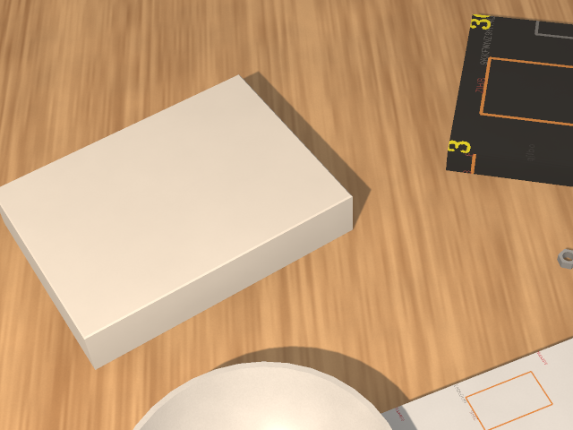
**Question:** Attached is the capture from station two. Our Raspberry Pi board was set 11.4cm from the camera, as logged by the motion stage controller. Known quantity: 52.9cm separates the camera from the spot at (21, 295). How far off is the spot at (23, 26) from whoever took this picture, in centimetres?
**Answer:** 66.2 centimetres.

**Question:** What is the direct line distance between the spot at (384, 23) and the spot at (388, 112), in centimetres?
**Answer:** 7.6 centimetres.

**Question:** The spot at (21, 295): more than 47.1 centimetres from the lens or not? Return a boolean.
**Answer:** True

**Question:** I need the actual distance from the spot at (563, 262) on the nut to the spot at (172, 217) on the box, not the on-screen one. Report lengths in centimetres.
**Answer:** 19.2 centimetres.

